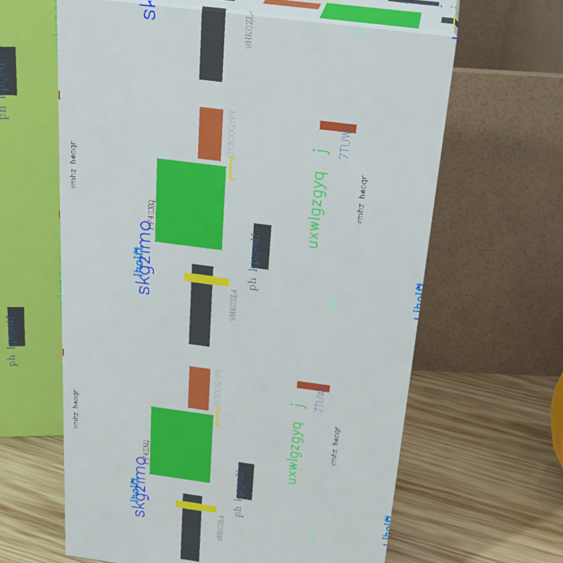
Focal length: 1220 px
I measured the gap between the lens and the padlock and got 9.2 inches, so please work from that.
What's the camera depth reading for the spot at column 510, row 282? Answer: Approx. 18.1 inches.
